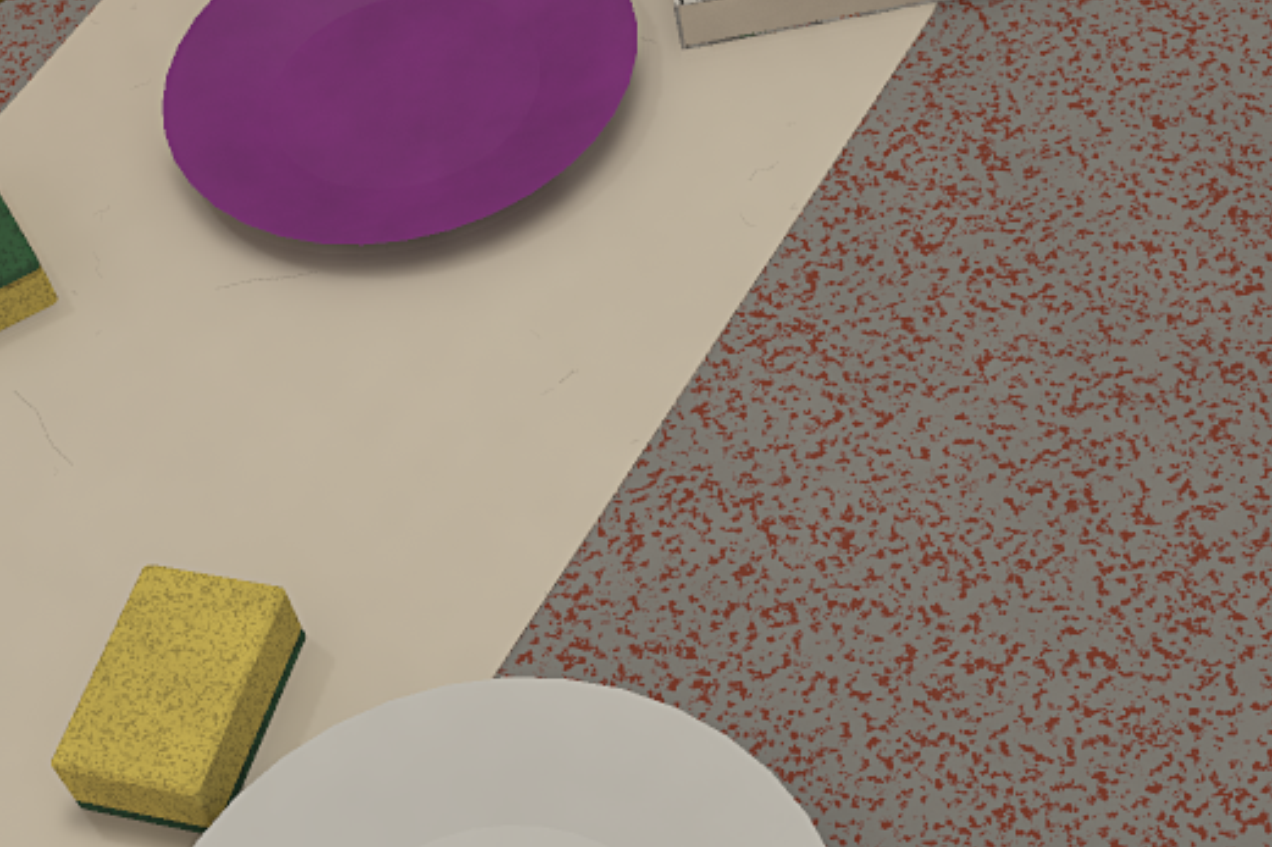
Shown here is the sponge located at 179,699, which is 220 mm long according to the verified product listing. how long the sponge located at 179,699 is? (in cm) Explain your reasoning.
Actual size = 22.0 cm (given)
Answer: 22.0 cm
